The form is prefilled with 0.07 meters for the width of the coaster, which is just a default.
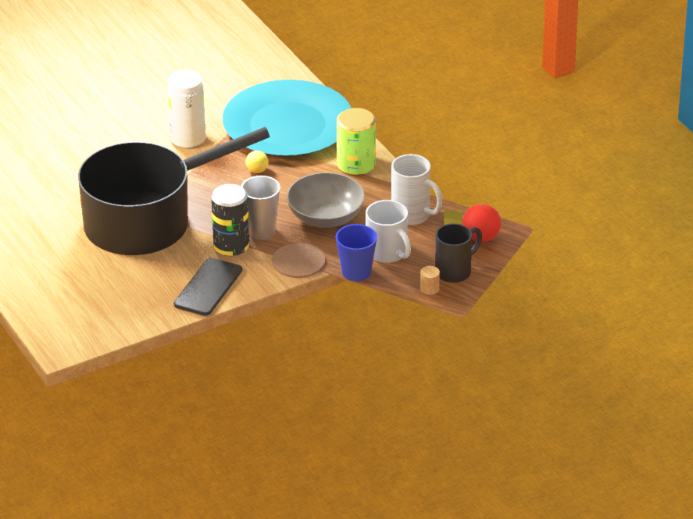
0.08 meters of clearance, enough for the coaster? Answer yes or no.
No

